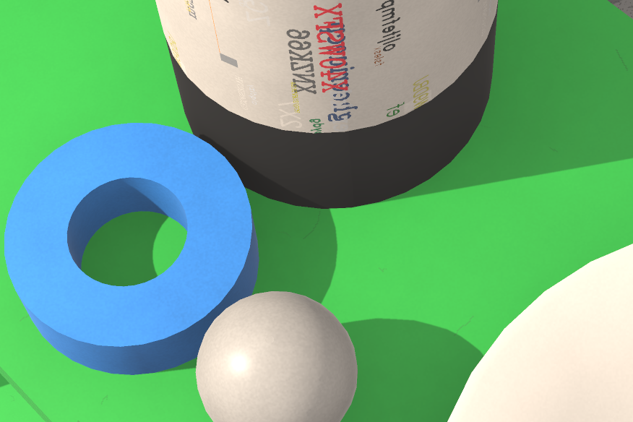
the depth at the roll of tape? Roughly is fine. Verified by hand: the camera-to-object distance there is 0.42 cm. That 0.42 cm doesn't fit this picture. I'd estimate 0.42 meters.
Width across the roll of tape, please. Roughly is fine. 0.06 meters
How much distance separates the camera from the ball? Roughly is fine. 0.37 meters
